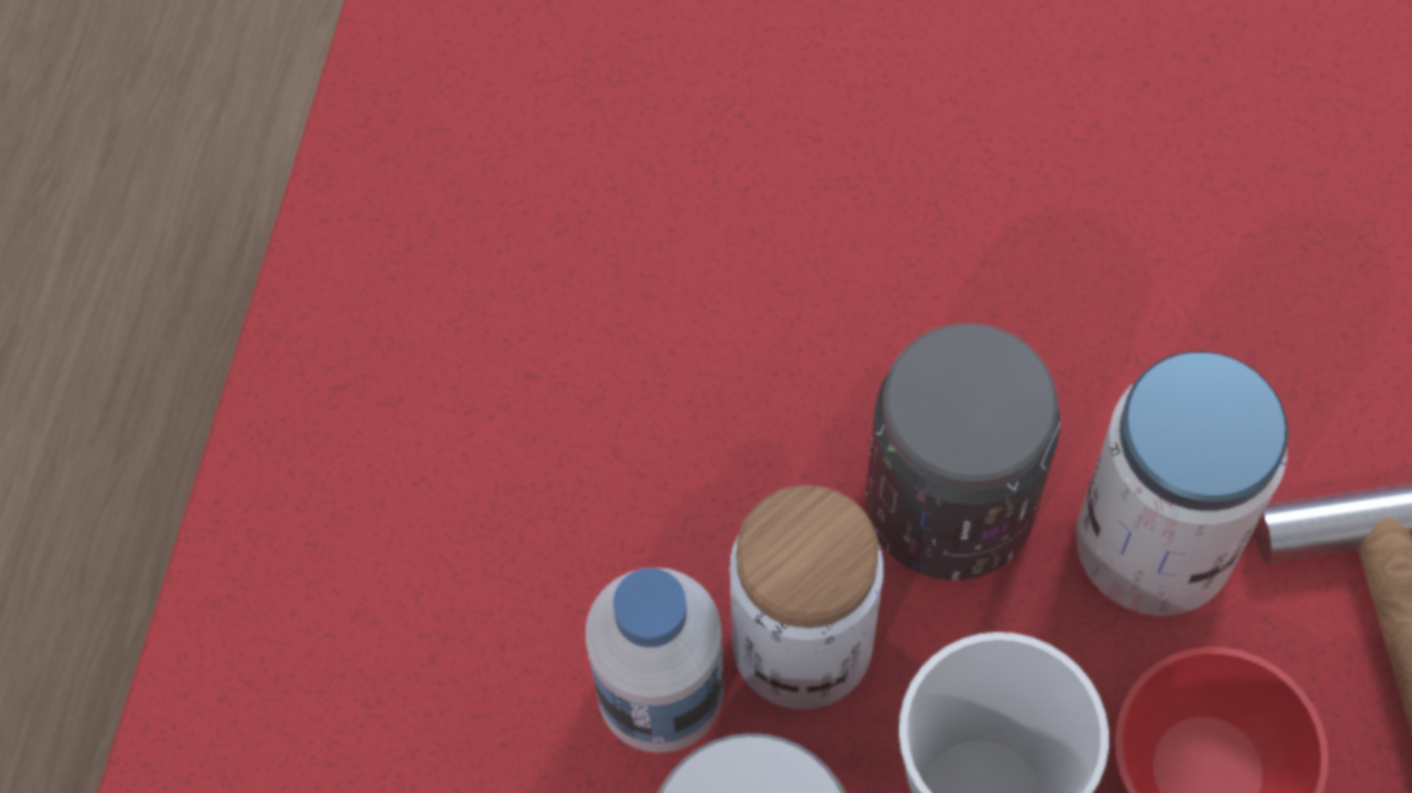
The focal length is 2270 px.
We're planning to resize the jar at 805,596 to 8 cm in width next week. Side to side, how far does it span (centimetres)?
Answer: 6.1 cm wide.
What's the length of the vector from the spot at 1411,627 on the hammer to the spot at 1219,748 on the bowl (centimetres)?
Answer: My estimate is 10.2 cm.
